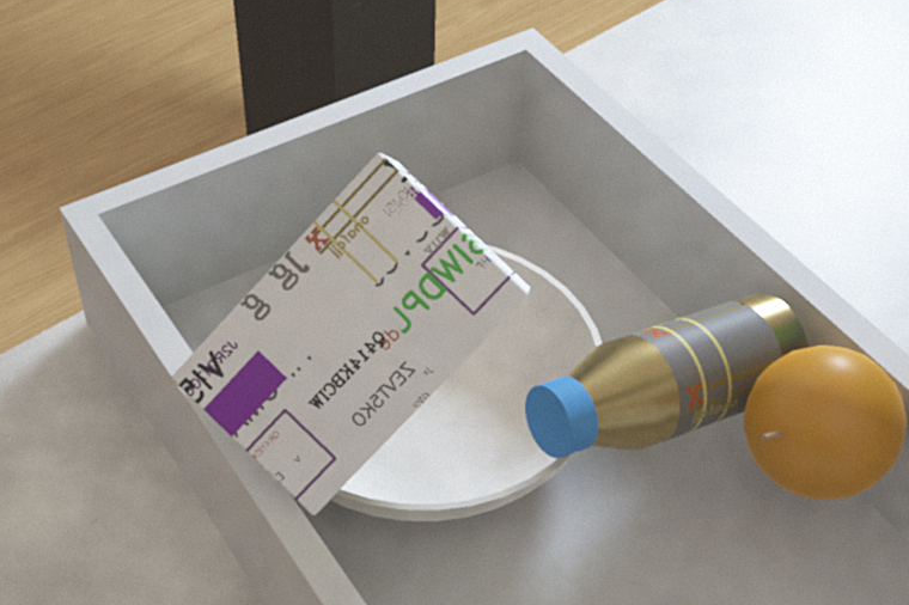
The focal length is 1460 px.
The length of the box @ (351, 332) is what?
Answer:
About 4.6 inches
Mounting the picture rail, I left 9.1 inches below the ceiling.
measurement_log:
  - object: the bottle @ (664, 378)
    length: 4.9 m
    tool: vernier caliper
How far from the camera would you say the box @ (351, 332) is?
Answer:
About 21.1 inches
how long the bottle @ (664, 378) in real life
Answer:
I think there's been a mix-up: it looks like 4.9 inches, not 4.9 m.
